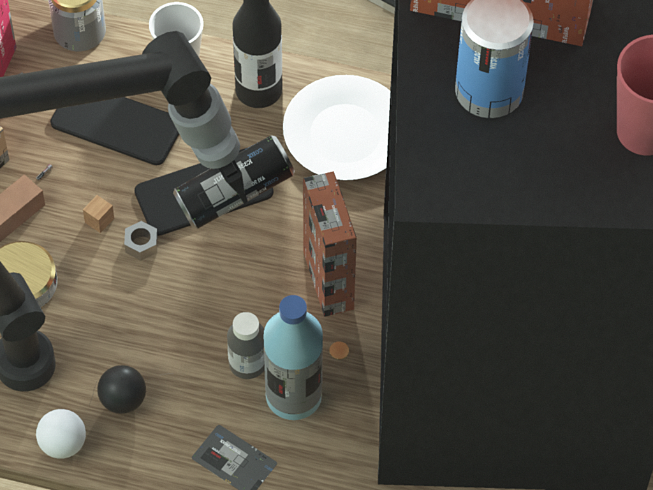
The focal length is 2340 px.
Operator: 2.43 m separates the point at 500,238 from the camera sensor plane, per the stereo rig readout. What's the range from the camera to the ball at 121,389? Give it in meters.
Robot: 2.96 m
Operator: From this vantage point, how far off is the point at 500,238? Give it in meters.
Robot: 2.43 m
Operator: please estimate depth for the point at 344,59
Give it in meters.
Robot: 4.36 m
